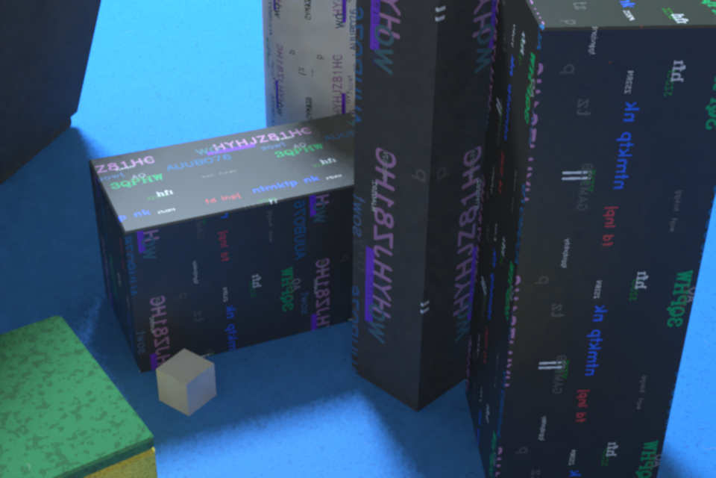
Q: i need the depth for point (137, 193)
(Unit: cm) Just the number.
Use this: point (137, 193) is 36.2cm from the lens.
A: 36.2
